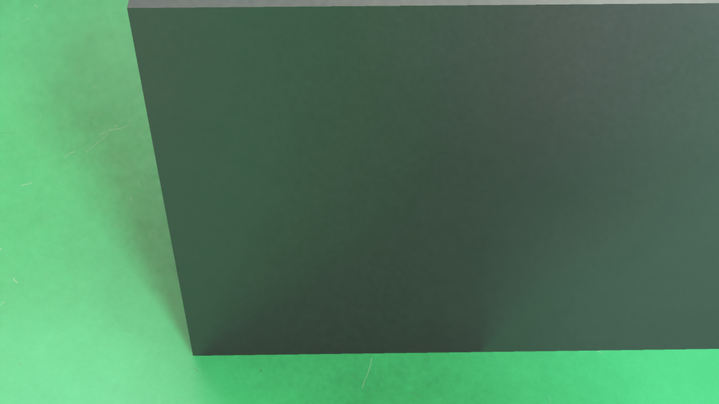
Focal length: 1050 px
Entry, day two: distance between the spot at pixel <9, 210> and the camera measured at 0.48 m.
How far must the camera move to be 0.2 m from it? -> 0.28 m
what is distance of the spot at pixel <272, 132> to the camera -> 0.337 m
